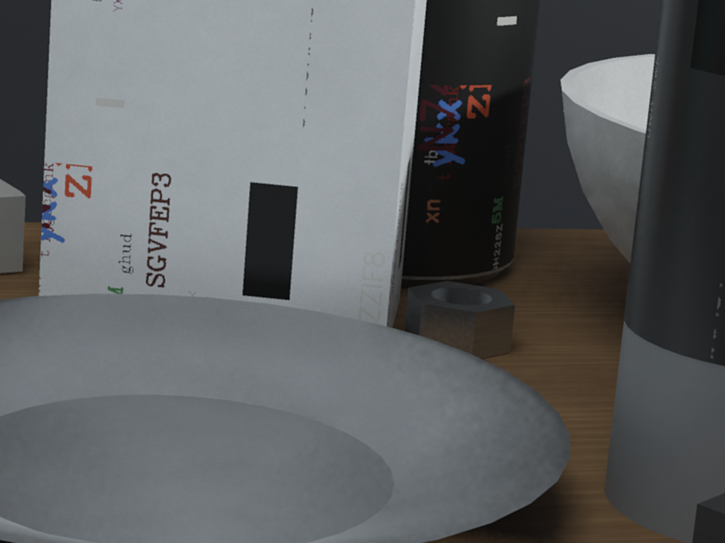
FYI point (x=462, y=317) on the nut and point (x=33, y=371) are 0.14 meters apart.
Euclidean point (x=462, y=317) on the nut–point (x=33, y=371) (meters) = 0.14
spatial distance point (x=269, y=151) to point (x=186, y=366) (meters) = 0.073
